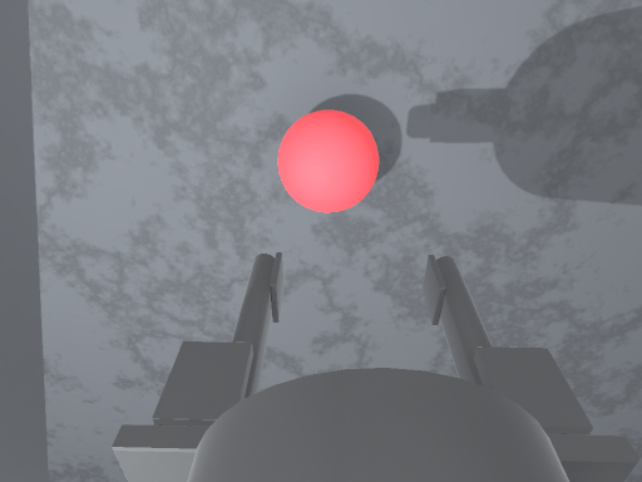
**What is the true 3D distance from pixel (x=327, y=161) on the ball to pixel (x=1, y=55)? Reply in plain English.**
About 44.7 inches.

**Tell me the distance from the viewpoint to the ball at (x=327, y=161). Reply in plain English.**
The camera is 9.5 inches from the ball at (x=327, y=161).

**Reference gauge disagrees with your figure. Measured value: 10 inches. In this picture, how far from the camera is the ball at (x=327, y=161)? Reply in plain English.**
The depth is 10 inches.

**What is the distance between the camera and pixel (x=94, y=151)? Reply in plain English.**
The depth is 12.8 inches.

